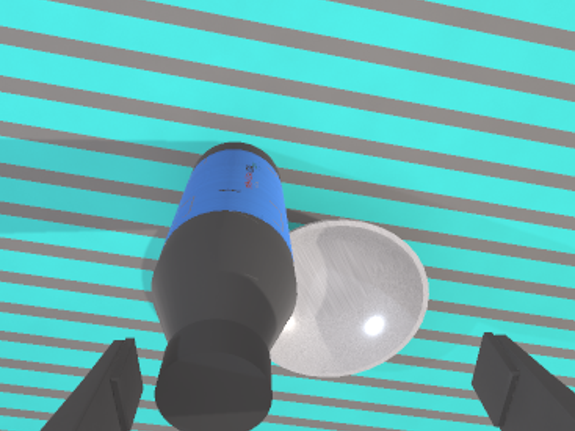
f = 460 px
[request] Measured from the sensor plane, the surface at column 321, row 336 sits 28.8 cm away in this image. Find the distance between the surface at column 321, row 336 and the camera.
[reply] 28.8 cm
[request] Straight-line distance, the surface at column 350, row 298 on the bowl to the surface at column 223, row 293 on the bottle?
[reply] Roughly 16.8 cm
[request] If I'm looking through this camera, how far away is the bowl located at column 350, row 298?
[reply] Roughly 28.6 cm
